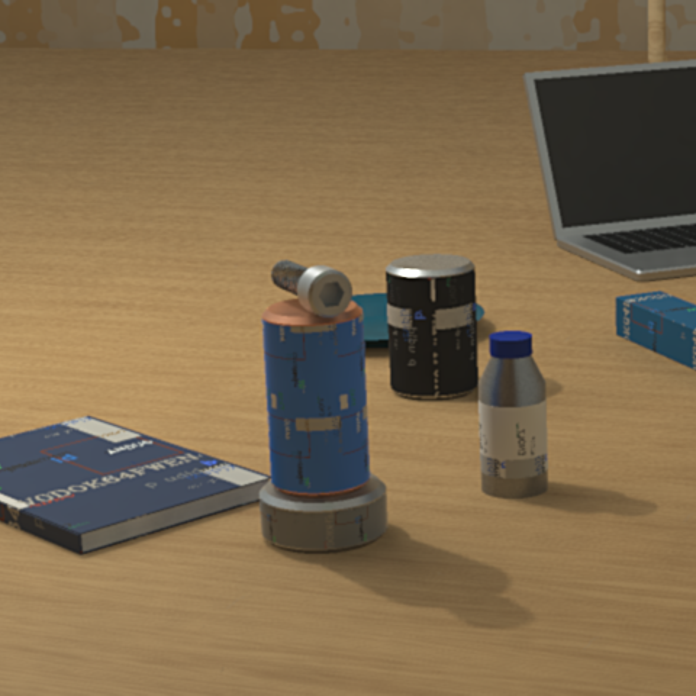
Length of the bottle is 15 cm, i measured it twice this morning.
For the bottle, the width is 6 cm.
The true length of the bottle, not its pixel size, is 15 cm.
